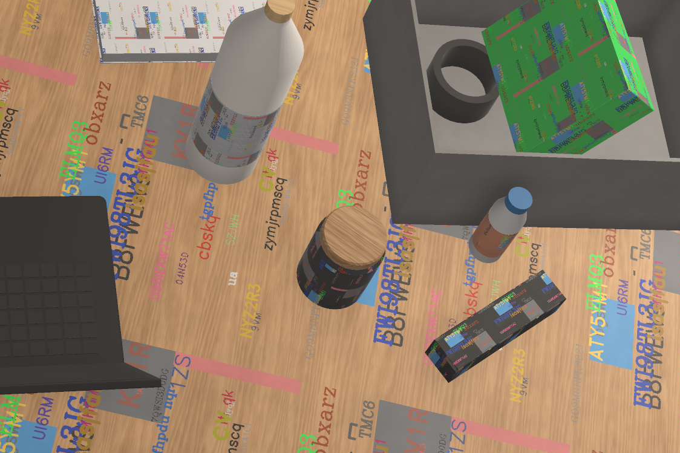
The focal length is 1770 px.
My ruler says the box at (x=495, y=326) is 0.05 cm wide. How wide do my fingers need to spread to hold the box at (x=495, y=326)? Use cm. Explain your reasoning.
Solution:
0.05 cm can't be right, so I'll go by the picture.
Distance from the camera ≈ 207.2 cm
Edge pixels: (483, 308), (507, 343)
Apparent size = √((507 - 483)² + (343 - 308)²) = 42 px
Actual size = distance from the camera × apparent size / focal length = 207.2 × 42 / 1770 = 4.9 cm
